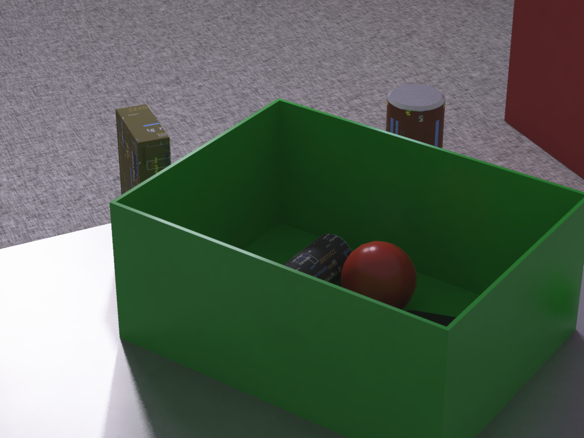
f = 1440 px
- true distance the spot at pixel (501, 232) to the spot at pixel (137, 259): 40 centimetres
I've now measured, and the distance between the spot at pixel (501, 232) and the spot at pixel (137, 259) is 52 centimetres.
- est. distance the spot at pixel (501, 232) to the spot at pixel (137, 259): 52 centimetres
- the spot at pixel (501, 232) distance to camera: 205 centimetres
